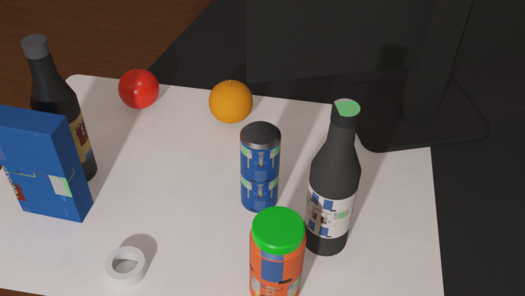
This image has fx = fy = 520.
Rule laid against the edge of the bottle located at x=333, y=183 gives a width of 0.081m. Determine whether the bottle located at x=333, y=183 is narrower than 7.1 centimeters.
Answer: No.
